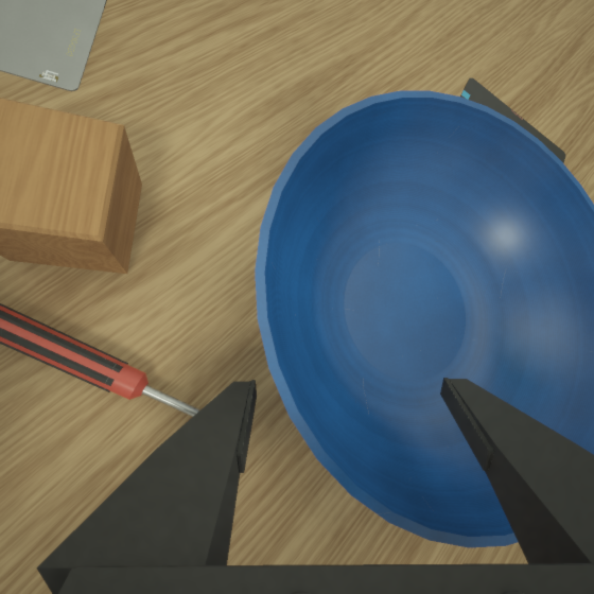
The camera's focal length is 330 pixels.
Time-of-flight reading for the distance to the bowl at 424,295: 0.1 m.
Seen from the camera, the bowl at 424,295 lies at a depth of 0.1 m.
